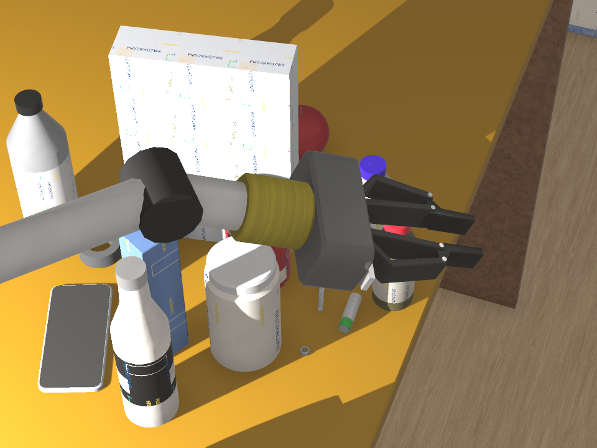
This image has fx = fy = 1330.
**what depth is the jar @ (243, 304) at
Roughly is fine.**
approx. 1.39m

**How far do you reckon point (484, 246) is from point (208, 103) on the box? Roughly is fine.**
approx. 1.28m

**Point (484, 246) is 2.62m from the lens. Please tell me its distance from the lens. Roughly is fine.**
2.62m

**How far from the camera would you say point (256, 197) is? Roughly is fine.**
approx. 1.13m

